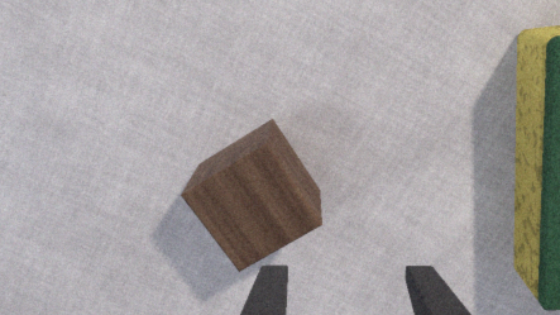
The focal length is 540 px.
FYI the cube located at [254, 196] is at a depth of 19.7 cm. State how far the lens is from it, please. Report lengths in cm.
19.7
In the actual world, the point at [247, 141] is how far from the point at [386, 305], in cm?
10.7
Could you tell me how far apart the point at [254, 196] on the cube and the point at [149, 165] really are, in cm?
6.1
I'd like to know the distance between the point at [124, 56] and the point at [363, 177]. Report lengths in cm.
11
